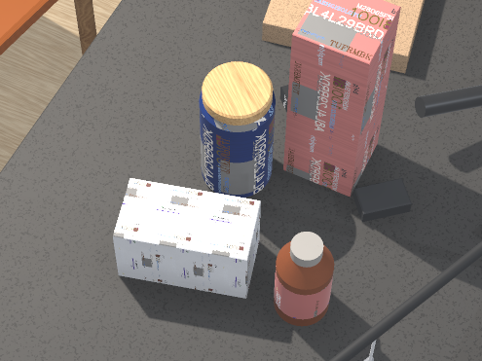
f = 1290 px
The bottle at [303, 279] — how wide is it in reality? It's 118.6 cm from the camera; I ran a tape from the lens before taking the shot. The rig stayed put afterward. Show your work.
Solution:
Distance = 118.6 cm (your figure)
Edge pixels: (275, 276), (331, 280)
Apparent size = √((331 - 275)² + (280 - 276)²) = 56 px
True size = distance × apparent size / focal length = 118.6 × 56 / 1290 = 5.1 cm
